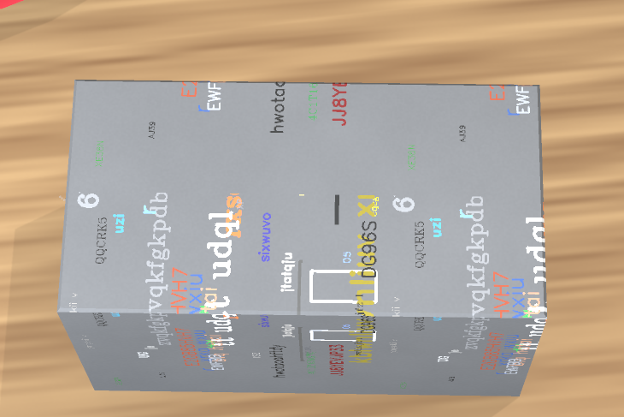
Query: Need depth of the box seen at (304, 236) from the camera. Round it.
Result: Roughly 44 centimeters.
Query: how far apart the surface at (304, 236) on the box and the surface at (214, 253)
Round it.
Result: Roughly 2 centimeters.
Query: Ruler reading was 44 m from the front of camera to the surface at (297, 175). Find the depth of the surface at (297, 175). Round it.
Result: That 44 m doesn't fit this picture. I'd estimate 44 centimeters.
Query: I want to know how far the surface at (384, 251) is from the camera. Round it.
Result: Roughly 44 centimeters.
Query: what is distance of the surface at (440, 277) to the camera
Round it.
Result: Roughly 43 centimeters.
